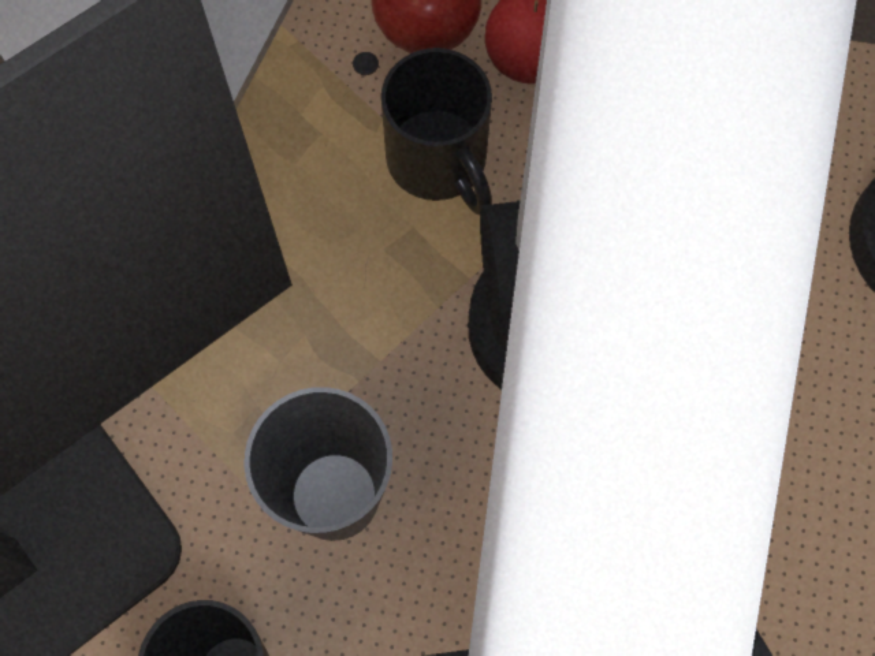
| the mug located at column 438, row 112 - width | 7 cm |
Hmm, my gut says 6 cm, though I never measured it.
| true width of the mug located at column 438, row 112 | 7 cm |
